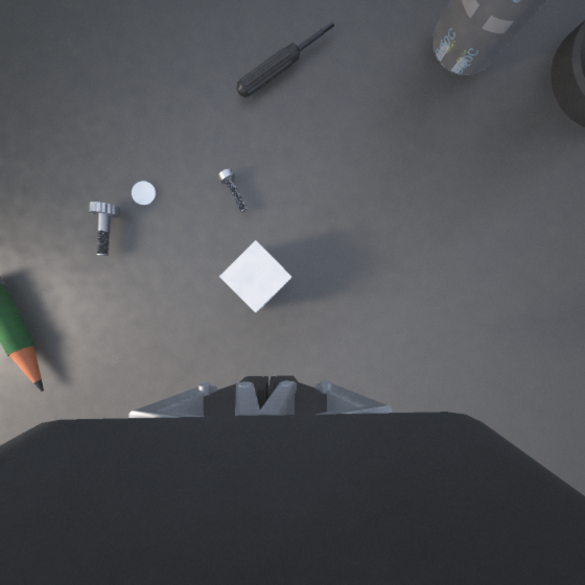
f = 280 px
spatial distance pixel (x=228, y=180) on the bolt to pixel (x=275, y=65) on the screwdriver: 93 mm
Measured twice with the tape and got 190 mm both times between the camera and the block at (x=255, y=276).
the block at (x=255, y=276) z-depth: 190 mm
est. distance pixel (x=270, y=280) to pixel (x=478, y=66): 228 mm
